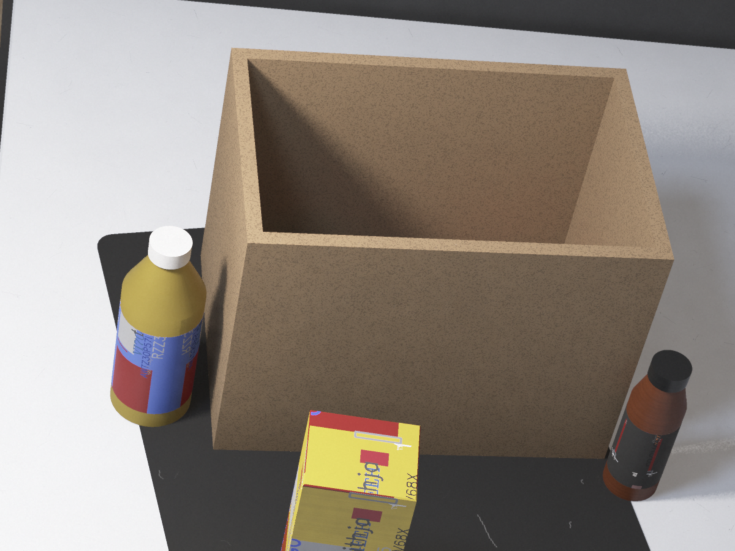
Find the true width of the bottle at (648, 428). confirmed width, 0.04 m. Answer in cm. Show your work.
Actual size: about 4.0 cm (as stated)
There's nothing to calculate: the width is 4.0 cm.
